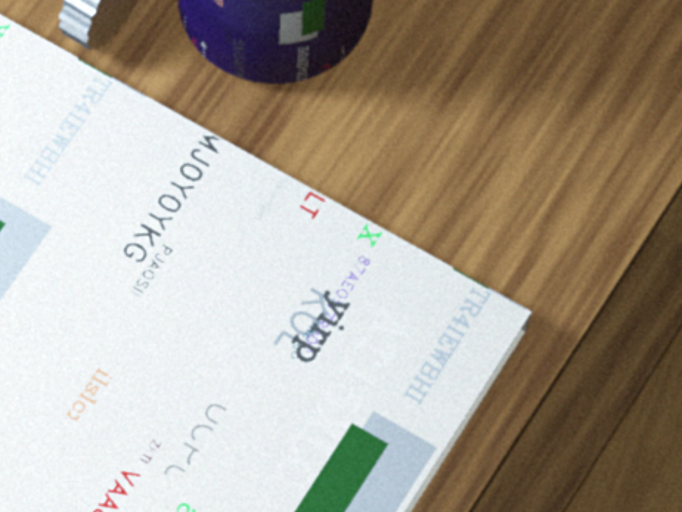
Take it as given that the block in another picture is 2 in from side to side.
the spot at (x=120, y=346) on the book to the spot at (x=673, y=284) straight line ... 16 in.
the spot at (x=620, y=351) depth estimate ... 51 in.
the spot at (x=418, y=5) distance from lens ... 40 in.
